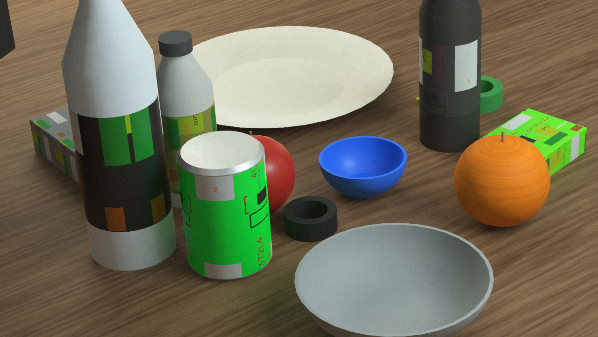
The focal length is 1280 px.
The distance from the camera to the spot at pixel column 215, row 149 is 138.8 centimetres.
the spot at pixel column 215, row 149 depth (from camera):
138.8 centimetres
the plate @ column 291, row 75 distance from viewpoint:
185.6 centimetres
